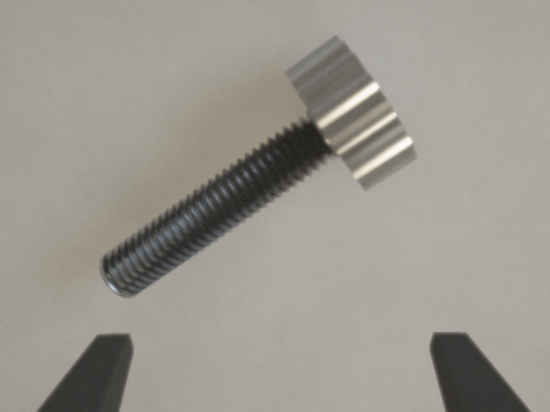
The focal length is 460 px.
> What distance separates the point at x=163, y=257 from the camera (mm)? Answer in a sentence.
The range from the camera to the point at x=163, y=257 is 130 mm.
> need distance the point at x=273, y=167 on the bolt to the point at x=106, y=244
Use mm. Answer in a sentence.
The straight-line distance between the point at x=273, y=167 on the bolt and the point at x=106, y=244 is 70 mm.
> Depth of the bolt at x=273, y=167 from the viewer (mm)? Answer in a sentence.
The distance between the lens and the bolt at x=273, y=167 is 121 mm.
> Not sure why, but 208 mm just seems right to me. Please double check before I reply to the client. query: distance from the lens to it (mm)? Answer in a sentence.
Relative to the camera, the bolt at x=273, y=167 sits at a depth of 121 mm.
